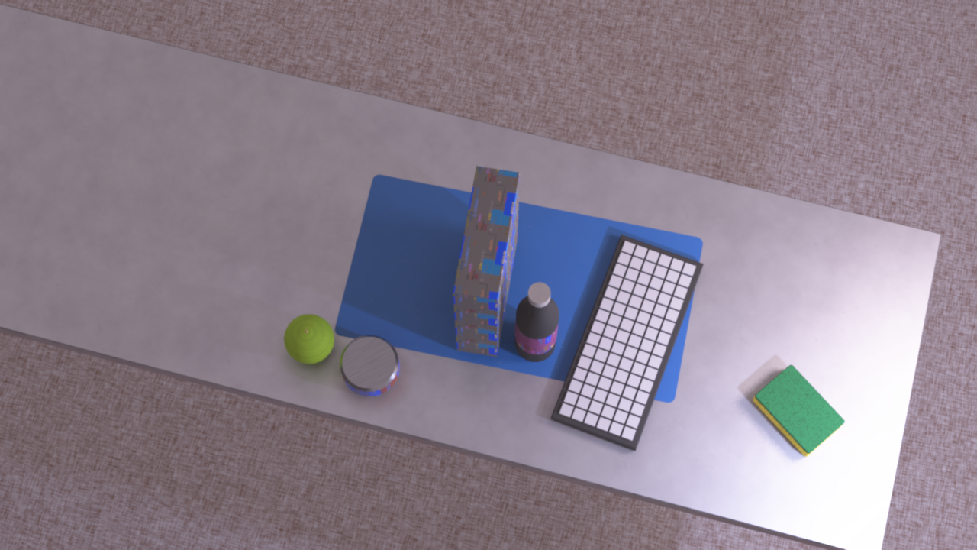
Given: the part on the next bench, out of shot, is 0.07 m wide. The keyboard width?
0.13 m
